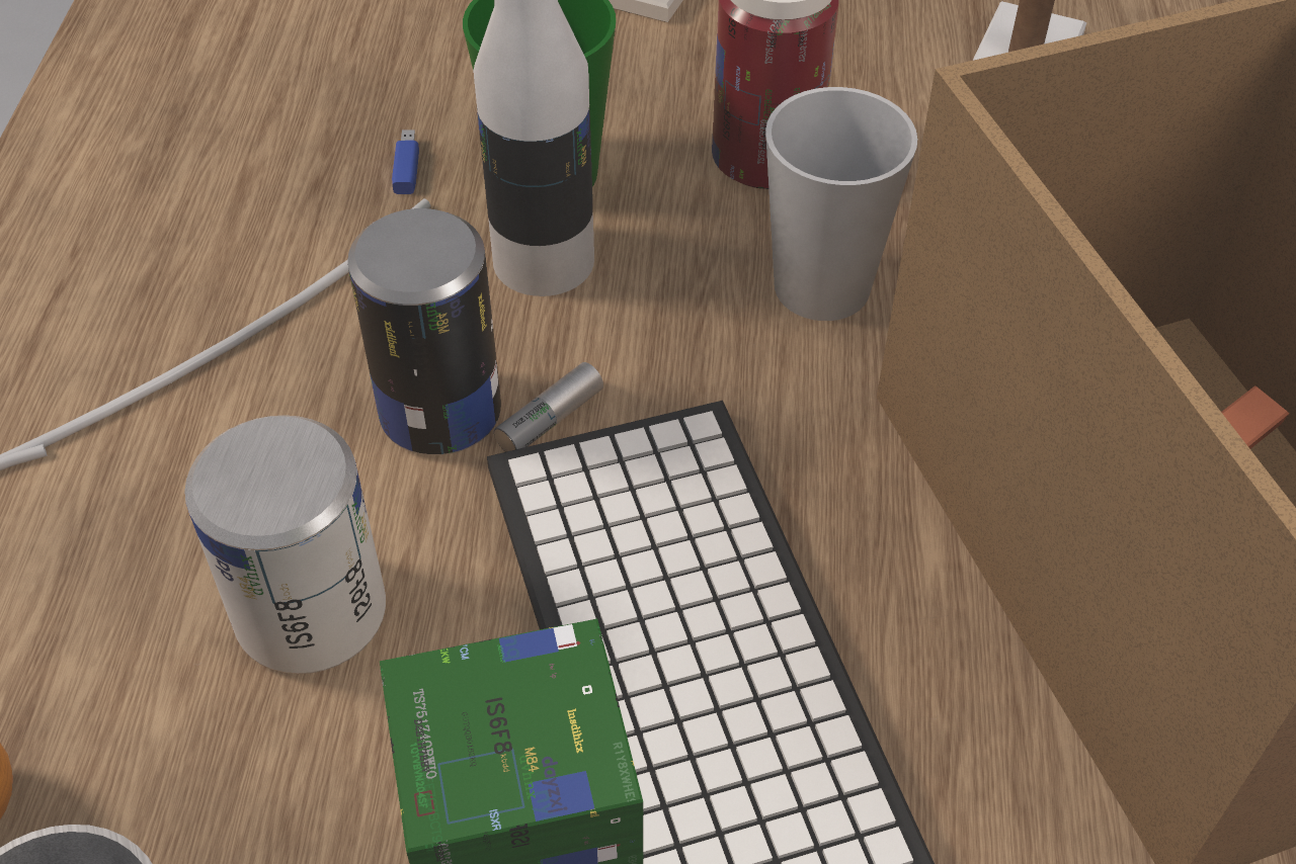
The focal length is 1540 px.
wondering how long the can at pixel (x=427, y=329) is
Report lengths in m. 0.131
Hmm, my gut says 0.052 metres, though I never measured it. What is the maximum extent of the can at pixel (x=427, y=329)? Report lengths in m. 0.131
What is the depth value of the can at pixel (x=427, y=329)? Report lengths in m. 0.74
